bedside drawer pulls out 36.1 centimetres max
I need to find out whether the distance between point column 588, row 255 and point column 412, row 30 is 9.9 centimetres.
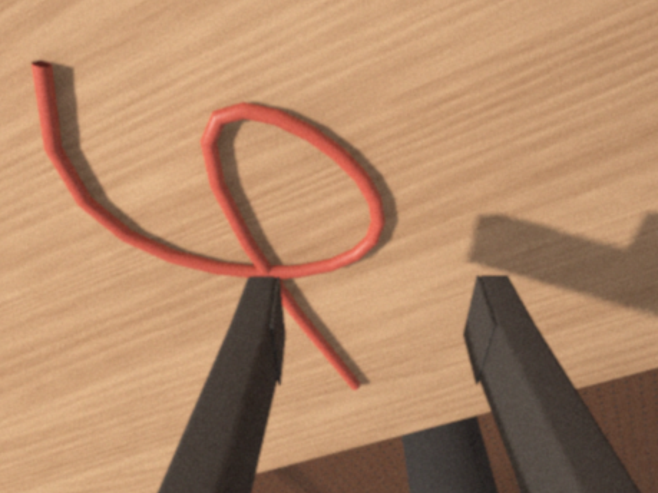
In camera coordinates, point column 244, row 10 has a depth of 14.5 centimetres.
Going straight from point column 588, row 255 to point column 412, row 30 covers 12 centimetres.
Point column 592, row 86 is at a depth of 16 centimetres.
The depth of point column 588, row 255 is 20.4 centimetres.
